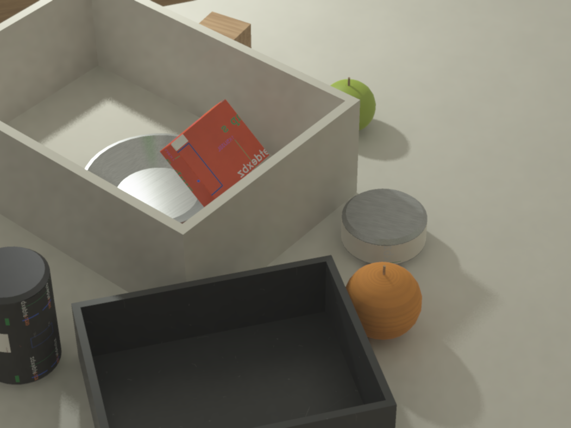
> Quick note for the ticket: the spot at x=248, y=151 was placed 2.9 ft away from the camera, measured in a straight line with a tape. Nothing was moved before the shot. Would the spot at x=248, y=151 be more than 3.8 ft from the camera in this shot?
No.
